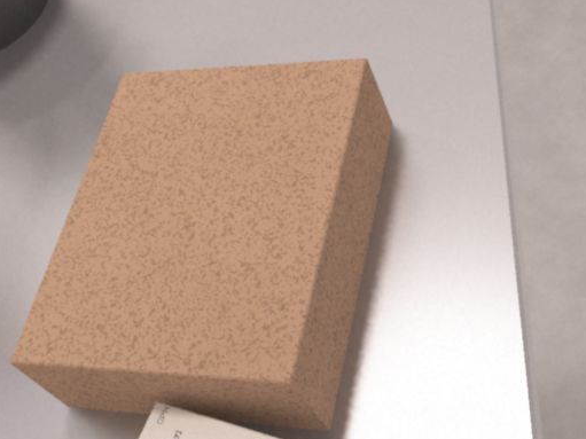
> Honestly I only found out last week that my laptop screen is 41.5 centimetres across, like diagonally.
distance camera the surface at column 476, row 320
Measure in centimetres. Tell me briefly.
Looks like 42.5 centimetres.
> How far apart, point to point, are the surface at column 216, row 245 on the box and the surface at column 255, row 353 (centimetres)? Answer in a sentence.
It comes to 6 centimetres.
